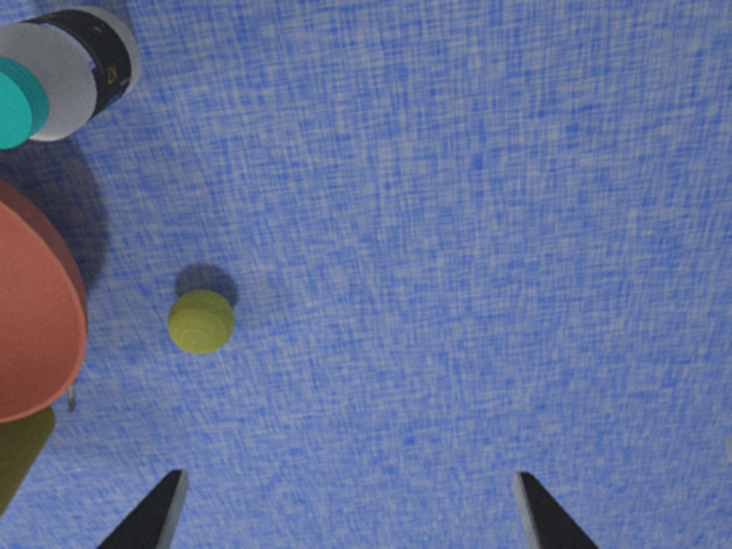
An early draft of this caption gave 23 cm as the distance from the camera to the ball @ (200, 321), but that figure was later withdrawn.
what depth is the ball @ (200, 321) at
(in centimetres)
About 31.9 cm.
